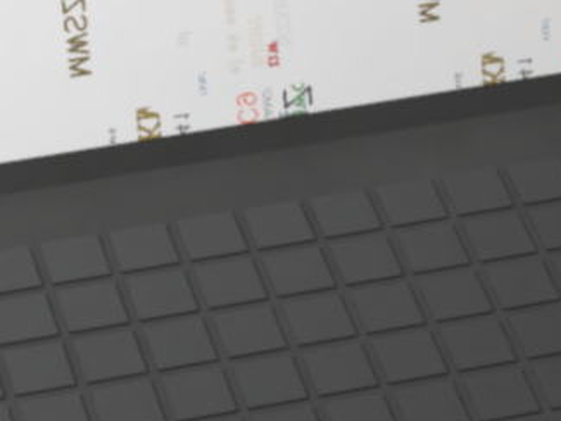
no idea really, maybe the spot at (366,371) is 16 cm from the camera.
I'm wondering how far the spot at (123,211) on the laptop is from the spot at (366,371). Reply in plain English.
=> About 8.9 cm apart.
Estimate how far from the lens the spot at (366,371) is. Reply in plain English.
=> About 88.1 cm from the camera.
